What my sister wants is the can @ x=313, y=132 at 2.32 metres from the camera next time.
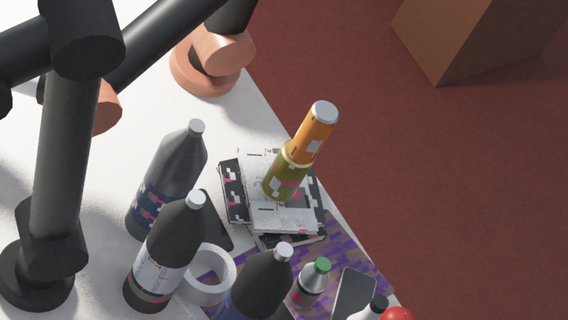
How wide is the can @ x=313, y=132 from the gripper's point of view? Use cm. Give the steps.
Depth ~ 305.2 cm
Opposite edges: (301, 125), (326, 139)
Size in pixels = sqrt((326 - 301)**2 + (139 - 125)**2) = 29 px
Focal length ~ 1690 px
Actual size = depth * size in pixels / focal length = 305.2 * 29 / 1690 = 5.2 cm
